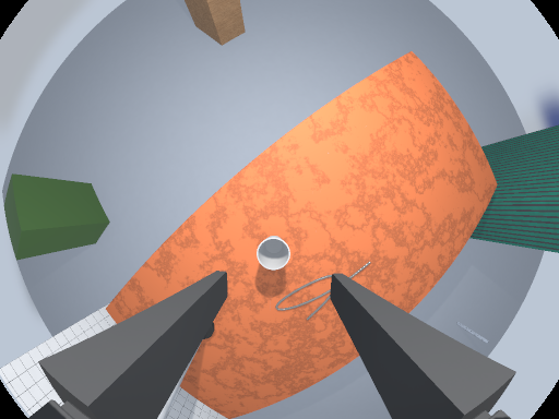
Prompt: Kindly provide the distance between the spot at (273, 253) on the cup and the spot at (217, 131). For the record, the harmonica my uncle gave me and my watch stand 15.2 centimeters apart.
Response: 125.1 centimeters

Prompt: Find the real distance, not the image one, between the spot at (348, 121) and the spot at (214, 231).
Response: 47.5 centimeters

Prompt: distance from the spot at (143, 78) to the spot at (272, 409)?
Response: 374.7 centimeters

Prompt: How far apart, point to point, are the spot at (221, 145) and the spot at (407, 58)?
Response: 130.9 centimeters

